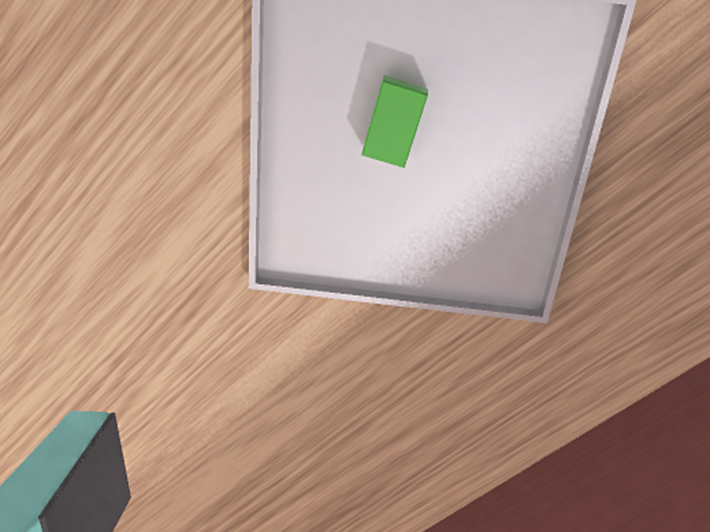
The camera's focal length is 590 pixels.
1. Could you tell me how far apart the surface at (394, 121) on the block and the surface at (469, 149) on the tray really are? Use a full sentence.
Between the surface at (394, 121) on the block and the surface at (469, 149) on the tray, the distance is 58 mm.
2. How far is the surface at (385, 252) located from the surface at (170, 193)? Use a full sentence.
The distance from the surface at (385, 252) to the surface at (170, 193) is 155 mm.
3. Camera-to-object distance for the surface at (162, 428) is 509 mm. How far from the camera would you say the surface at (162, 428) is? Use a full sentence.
The camera is separated from the surface at (162, 428) by 509 mm.
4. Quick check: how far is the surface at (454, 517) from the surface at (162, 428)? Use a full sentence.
The surface at (454, 517) and the surface at (162, 428) are 548 mm apart.
